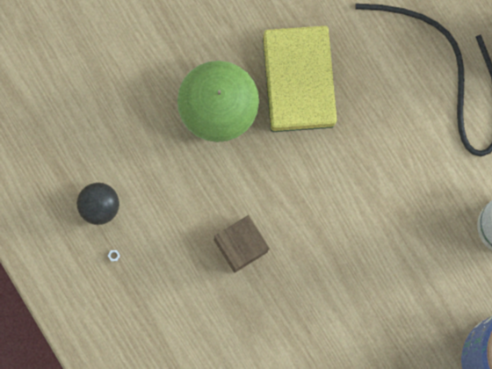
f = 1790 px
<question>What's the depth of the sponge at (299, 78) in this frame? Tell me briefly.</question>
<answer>Close to 1.69 m.</answer>
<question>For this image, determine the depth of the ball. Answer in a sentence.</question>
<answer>It's about 1.65 m away.</answer>
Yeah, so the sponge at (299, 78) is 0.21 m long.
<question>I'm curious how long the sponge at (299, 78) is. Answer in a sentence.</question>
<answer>The answer is 0.21 m.</answer>
